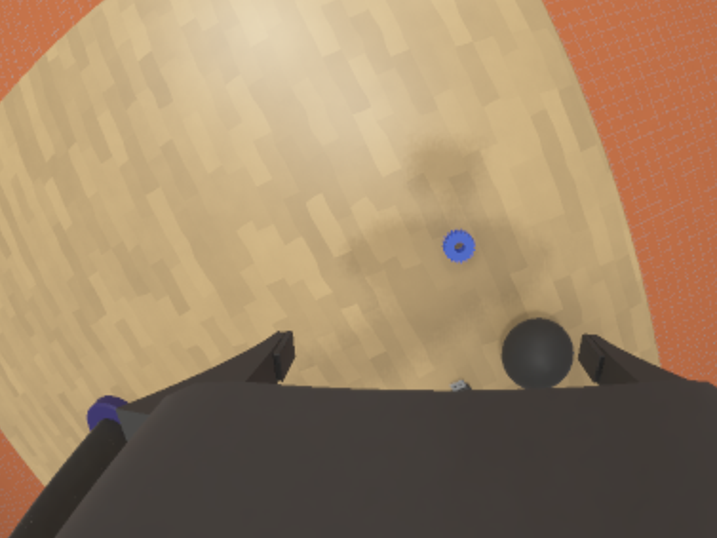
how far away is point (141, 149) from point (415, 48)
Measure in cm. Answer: About 26 cm.
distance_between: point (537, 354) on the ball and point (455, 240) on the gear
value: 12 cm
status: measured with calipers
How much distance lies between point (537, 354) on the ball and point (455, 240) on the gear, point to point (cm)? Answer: 12 cm.
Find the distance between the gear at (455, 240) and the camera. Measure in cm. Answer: About 37 cm.
